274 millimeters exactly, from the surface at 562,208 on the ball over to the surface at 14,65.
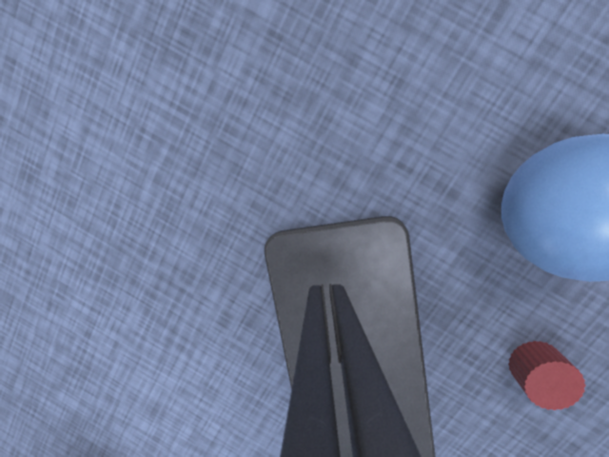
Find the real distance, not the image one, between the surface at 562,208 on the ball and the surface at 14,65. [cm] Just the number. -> 27.4
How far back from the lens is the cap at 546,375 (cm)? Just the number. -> 15.9
